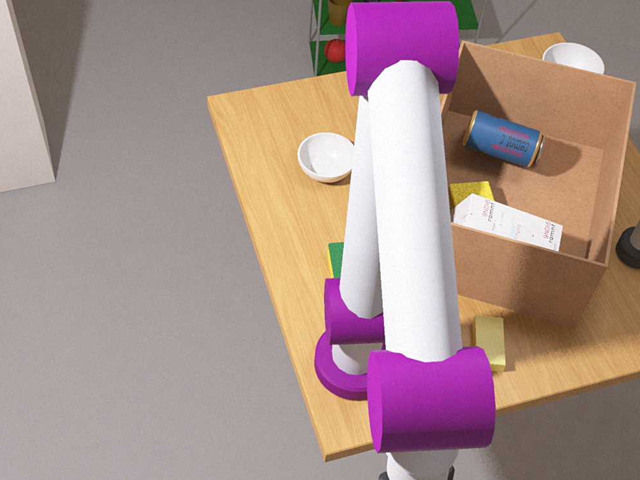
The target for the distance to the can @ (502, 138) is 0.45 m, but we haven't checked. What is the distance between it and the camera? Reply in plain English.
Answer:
I'd estimate 1.6 m.
